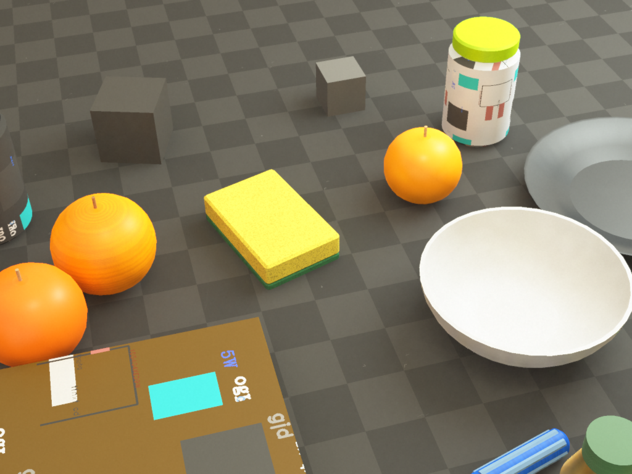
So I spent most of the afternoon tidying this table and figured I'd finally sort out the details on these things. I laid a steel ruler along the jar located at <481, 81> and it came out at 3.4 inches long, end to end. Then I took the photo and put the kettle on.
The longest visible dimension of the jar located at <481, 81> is 3.4 inches.
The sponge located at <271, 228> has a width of 2.1 inches.
